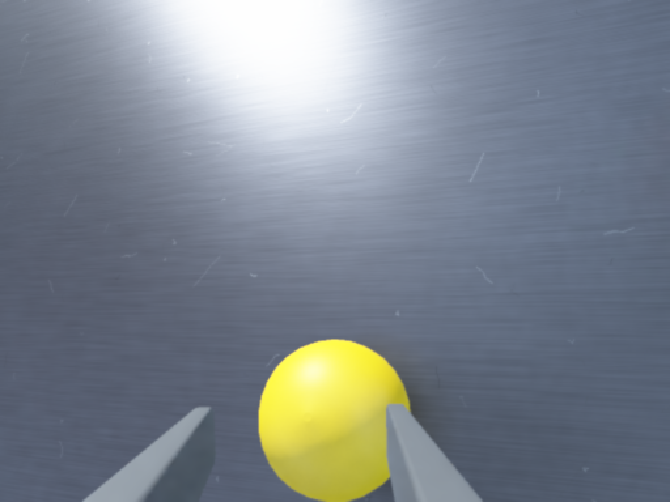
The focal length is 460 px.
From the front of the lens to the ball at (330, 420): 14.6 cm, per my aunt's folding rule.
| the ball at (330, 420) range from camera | 14.6 cm |
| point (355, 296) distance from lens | 21.5 cm |
